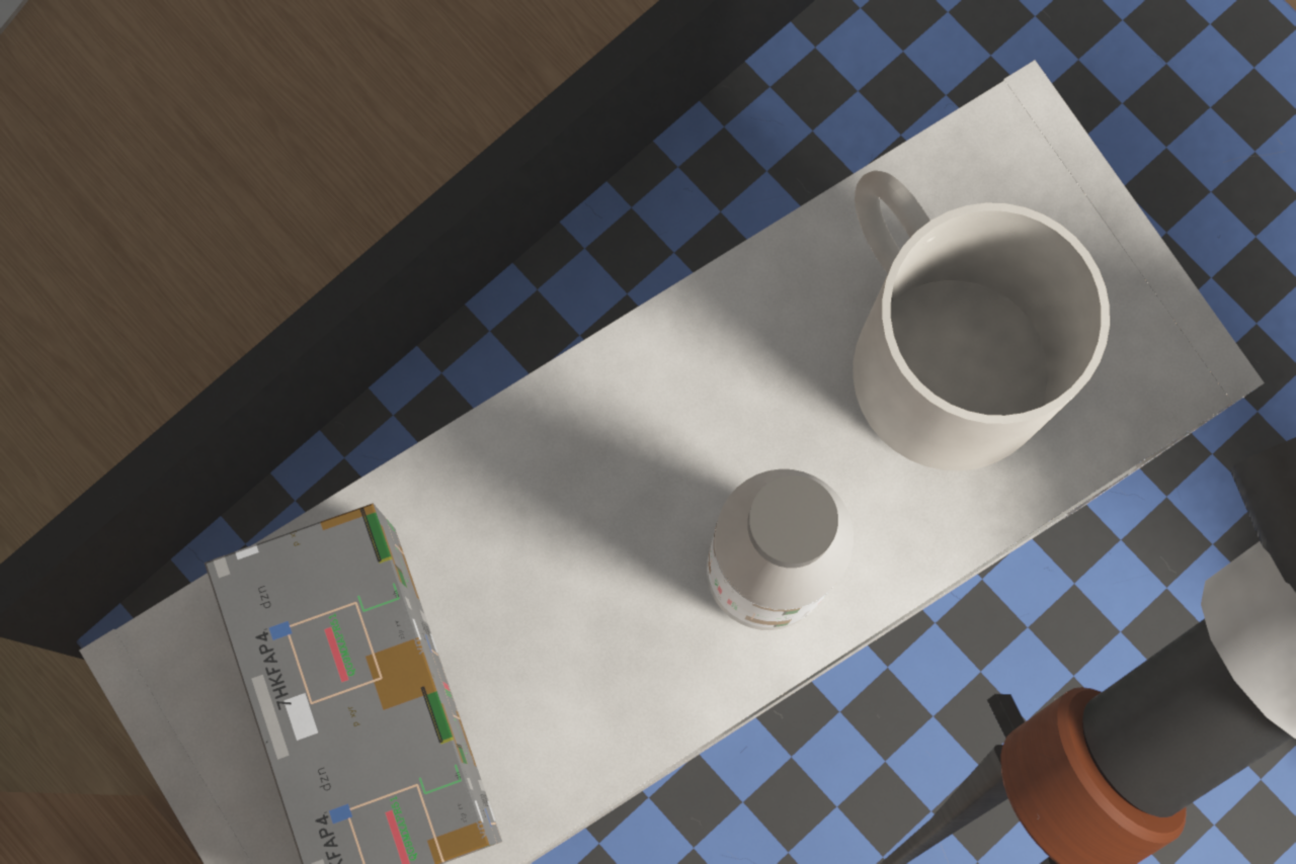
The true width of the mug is 89 mm.
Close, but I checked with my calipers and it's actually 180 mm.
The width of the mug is 180 mm.
